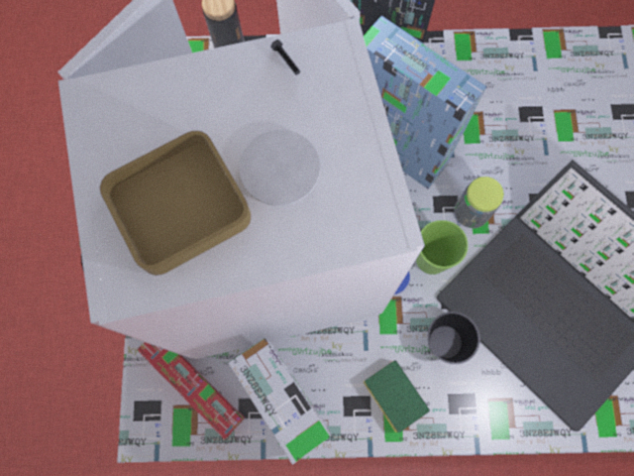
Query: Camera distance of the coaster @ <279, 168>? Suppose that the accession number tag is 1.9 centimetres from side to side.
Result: 65.3 centimetres.
